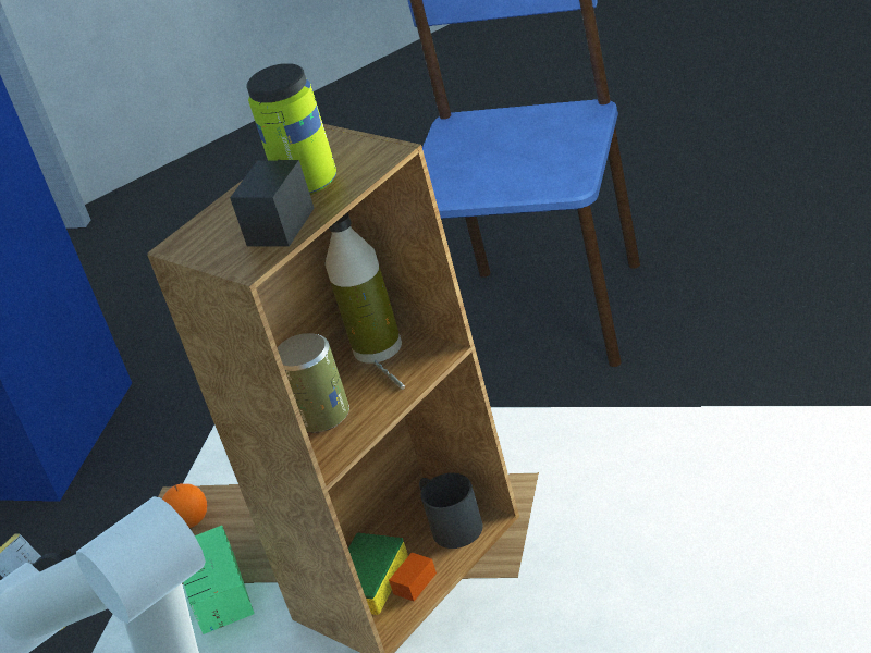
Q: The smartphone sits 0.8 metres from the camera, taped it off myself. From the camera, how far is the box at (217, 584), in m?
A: 2.25 metres.
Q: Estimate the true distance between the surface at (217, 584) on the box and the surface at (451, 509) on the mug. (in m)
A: 0.34 metres.
